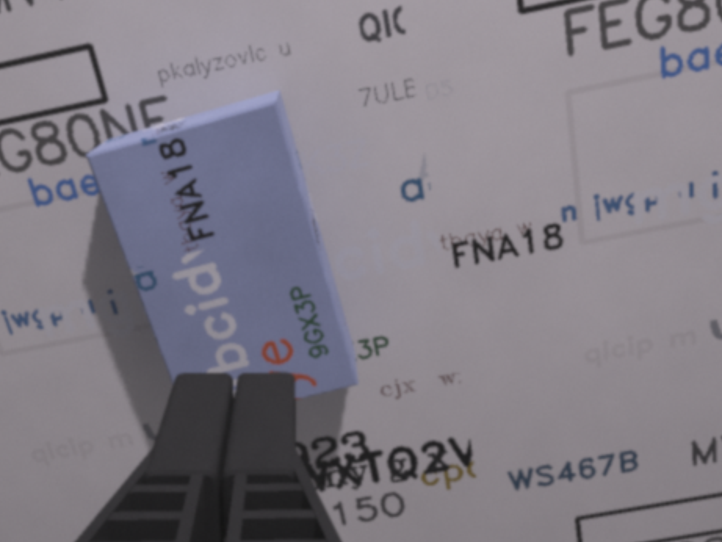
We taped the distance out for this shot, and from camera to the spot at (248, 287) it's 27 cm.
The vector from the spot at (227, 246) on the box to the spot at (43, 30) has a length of 10.1 cm.
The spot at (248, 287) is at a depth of 27 cm.
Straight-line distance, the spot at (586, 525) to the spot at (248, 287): 19.3 cm.
